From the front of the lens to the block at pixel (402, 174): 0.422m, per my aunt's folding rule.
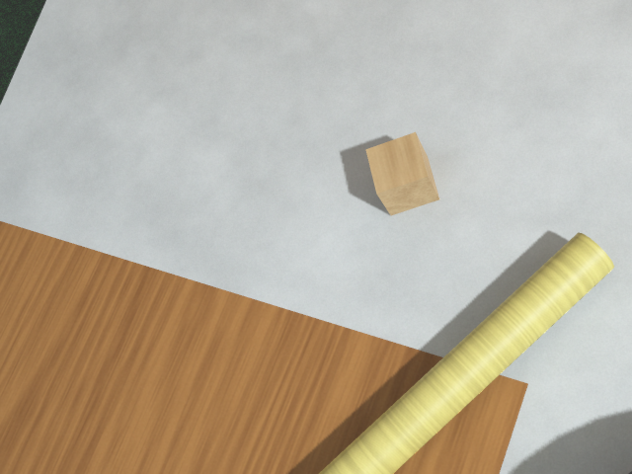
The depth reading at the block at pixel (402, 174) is 0.422m.
